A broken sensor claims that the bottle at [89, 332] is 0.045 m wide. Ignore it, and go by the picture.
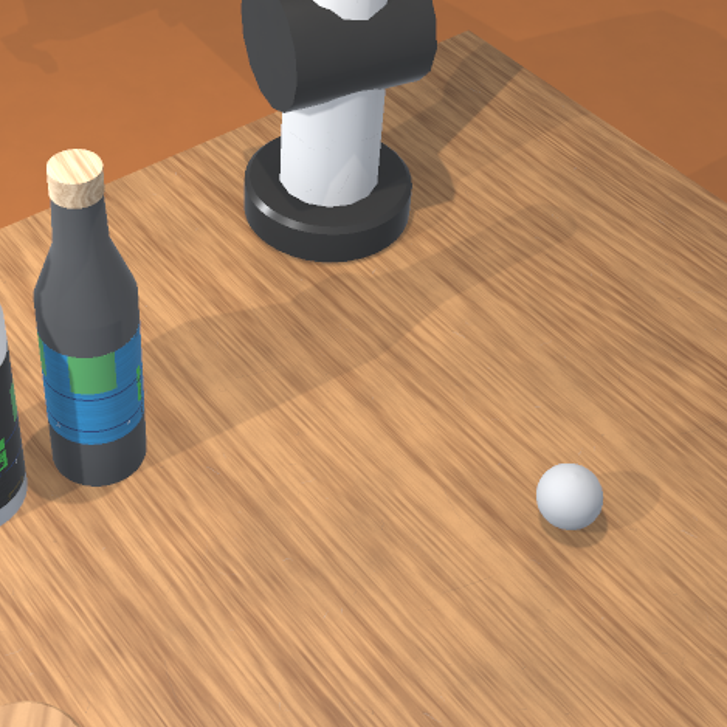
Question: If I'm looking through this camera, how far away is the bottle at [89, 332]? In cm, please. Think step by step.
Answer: Physical size ≈ 5.7 cm
Edges: (37, 322), (138, 313)
Size in the image = √((138 − 37)² + (322 − 313)²) = 101 px
Focal length ≈ 1420 px
Distance from the camera = focal length × physical size / size in the image = 1420 × 5.7 / 101 = 80.1 cm
